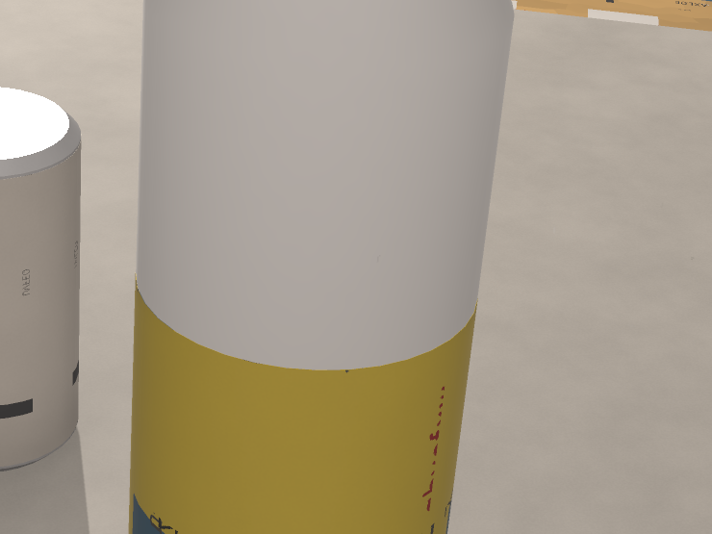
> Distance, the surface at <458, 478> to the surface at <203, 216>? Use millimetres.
270 mm
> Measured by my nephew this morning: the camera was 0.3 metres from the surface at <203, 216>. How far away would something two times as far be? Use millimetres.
600 mm
